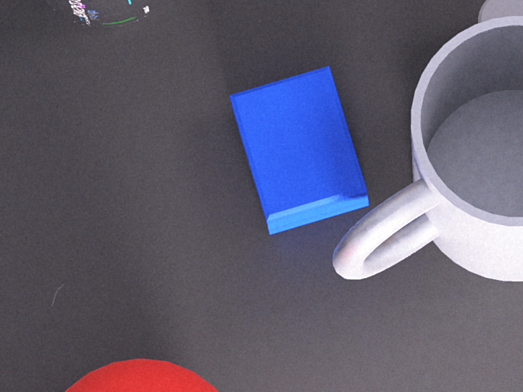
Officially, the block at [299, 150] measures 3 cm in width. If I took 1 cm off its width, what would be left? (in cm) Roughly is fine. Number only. 2
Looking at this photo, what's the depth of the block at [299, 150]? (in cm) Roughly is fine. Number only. 116
